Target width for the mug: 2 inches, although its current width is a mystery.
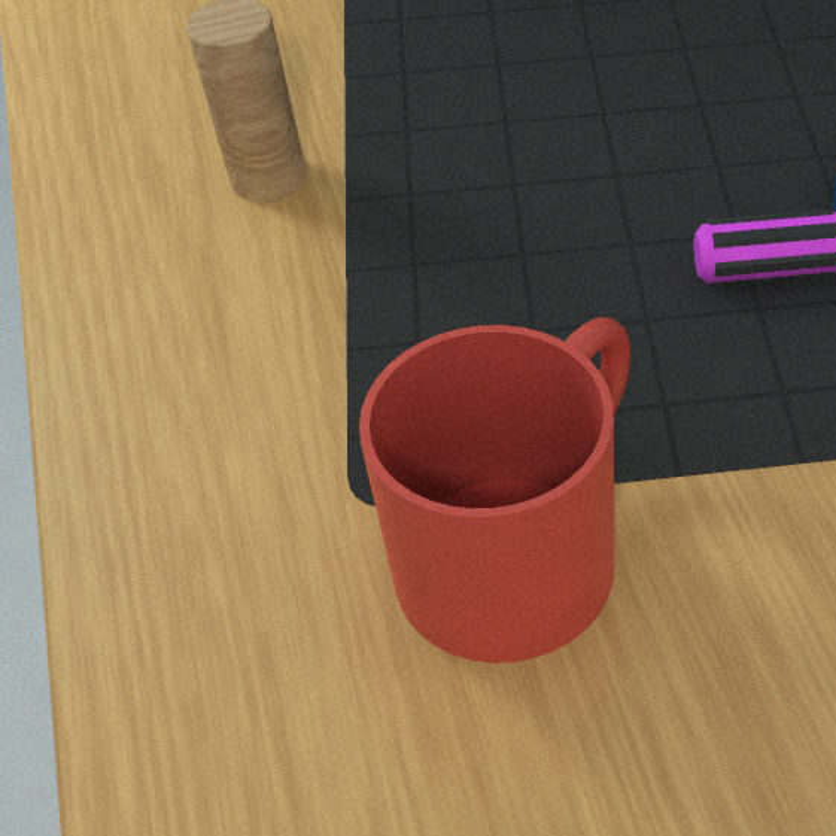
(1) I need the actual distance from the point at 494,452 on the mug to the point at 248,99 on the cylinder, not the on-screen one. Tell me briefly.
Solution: I get 8 inches.
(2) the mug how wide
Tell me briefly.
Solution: It's about 3 inches across.
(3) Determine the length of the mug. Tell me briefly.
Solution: Roughly 4 inches at its longest.
